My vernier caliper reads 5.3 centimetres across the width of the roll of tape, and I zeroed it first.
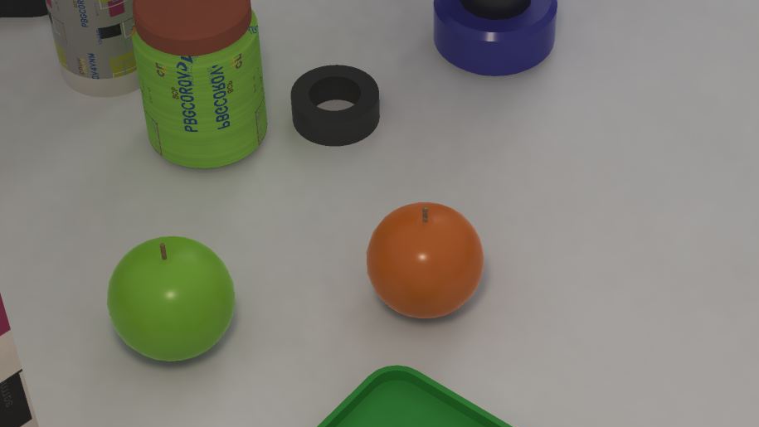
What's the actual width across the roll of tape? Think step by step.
Real span ≈ 5.3 cm (your figure)
No estimate is needed, so the answer is 5.3 cm.
